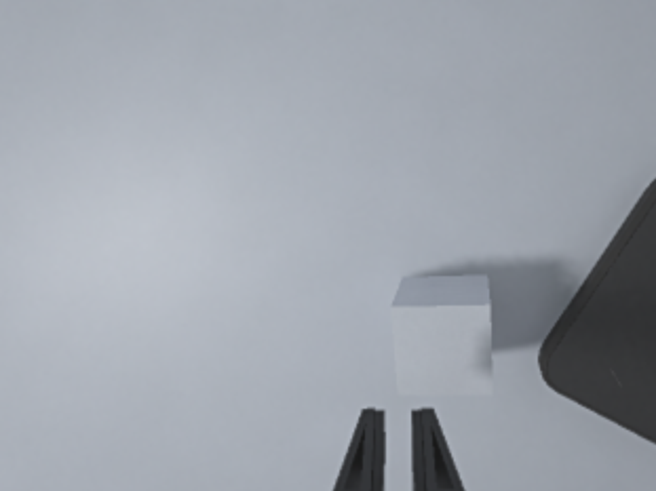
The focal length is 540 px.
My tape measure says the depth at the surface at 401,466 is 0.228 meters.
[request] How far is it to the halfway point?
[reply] 0.114 meters
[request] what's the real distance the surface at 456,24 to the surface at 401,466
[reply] 0.176 meters
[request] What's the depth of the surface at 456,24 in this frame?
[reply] 0.18 meters
